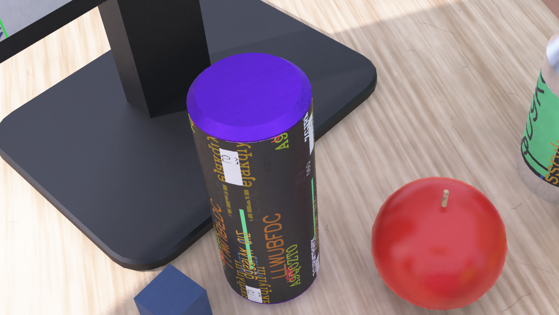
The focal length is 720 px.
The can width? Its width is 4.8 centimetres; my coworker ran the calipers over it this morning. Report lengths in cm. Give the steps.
Real size = 4.8 cm (as stated)
No estimate is needed, so the answer is 4.8 cm.
